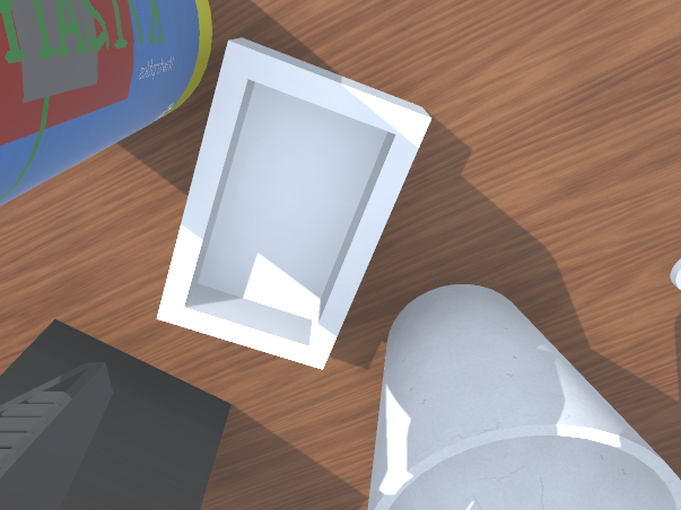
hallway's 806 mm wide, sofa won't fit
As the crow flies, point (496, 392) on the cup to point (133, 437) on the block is 123 mm.
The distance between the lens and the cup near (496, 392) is 122 mm.
